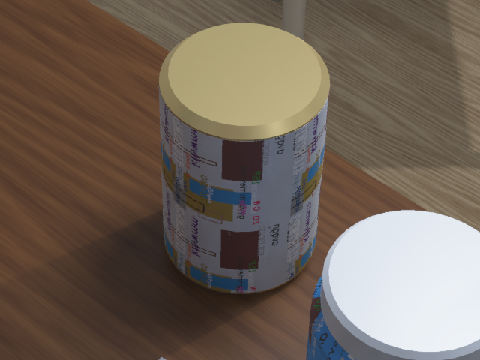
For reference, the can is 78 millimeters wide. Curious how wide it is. 78 millimeters
